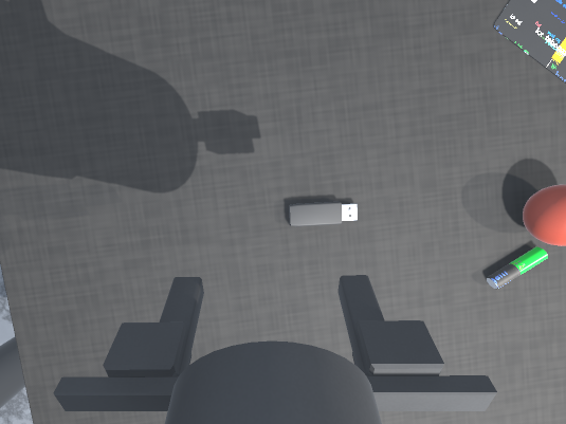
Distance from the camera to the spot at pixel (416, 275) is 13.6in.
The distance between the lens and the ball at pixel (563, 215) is 11.9in.
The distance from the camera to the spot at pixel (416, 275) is 13.6in.
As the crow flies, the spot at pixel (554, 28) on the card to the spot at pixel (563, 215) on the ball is 7.3in.
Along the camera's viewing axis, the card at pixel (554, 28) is 13.5in out.
